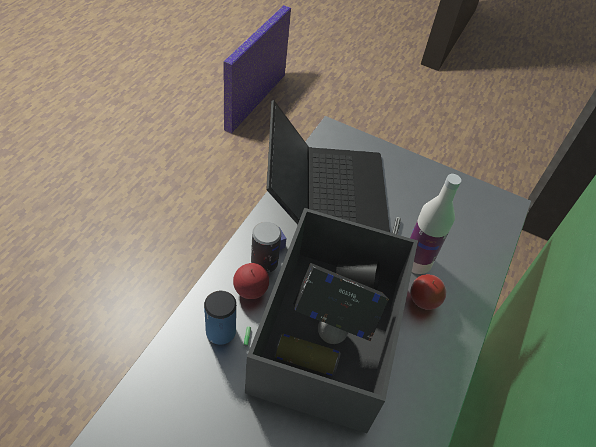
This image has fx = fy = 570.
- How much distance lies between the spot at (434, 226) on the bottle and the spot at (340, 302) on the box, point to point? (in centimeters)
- 28.6 cm
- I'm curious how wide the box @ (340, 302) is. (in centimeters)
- 10 cm
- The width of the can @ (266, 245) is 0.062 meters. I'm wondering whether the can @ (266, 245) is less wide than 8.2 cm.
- Yes
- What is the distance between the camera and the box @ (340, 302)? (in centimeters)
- 111.1 cm
